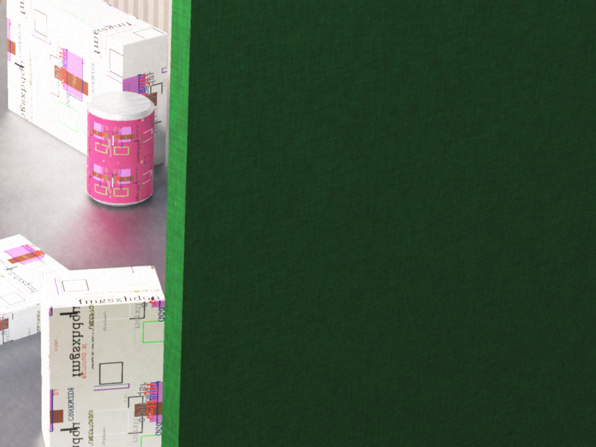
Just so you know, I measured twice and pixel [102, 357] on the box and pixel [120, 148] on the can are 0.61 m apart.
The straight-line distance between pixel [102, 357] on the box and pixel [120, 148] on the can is 0.61 m.
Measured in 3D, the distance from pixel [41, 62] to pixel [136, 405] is 0.87 m.
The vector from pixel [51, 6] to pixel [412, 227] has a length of 1.06 m.
